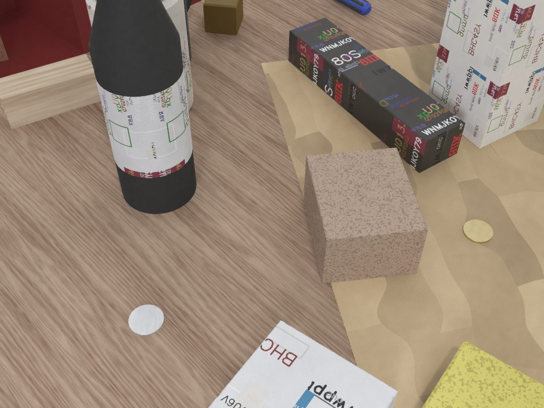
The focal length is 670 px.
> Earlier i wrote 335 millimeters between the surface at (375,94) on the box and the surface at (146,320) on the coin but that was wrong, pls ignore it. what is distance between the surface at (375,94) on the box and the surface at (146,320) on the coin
269 millimeters
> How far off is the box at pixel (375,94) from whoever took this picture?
567 millimeters
